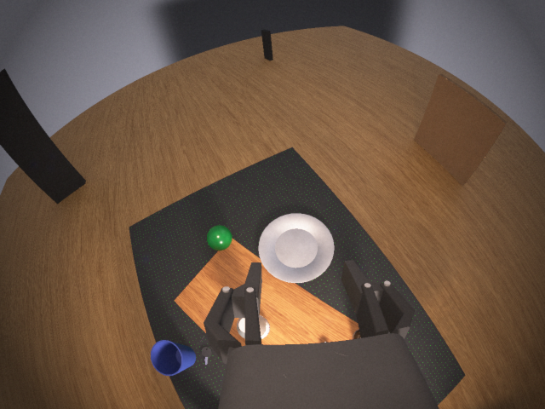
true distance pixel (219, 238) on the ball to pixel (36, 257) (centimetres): 243
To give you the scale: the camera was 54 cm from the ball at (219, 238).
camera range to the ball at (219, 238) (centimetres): 54
